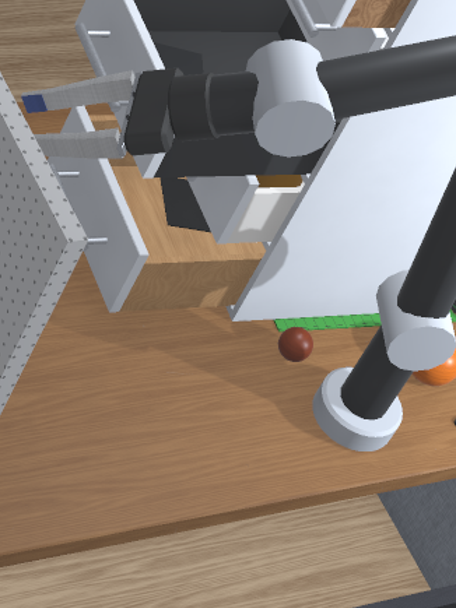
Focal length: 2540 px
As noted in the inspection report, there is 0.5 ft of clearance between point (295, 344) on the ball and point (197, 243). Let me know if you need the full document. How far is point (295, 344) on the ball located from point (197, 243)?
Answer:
0.5 ft
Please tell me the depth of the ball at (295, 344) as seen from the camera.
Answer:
8.1 ft
